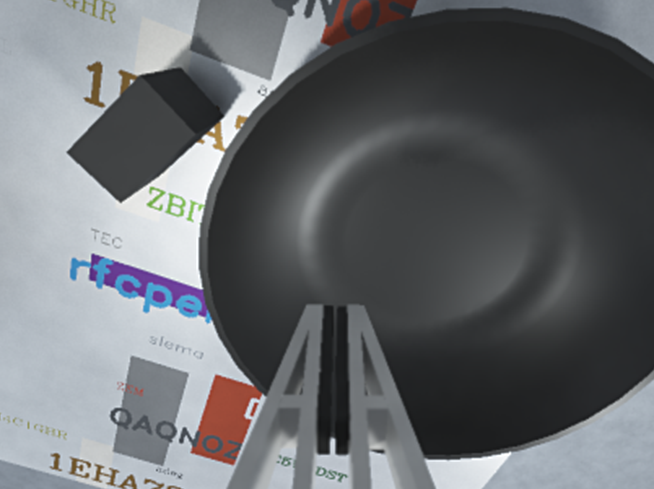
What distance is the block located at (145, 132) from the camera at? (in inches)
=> 5.1 inches.
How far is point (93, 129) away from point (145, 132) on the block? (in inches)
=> 0.7 inches.
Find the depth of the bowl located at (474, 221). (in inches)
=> 6.3 inches.
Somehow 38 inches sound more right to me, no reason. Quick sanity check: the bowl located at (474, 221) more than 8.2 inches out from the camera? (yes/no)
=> No.
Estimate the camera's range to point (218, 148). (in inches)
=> 6.3 inches.
